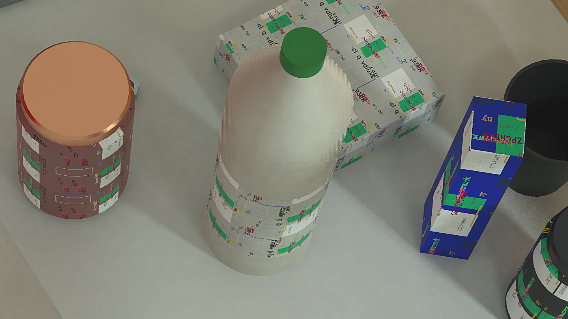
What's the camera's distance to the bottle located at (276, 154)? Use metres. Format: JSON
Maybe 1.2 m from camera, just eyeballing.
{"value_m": 1.32}

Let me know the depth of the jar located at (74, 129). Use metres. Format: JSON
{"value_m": 1.4}

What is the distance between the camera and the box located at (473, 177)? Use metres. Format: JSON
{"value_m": 1.41}

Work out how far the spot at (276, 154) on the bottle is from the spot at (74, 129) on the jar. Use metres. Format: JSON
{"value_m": 0.17}

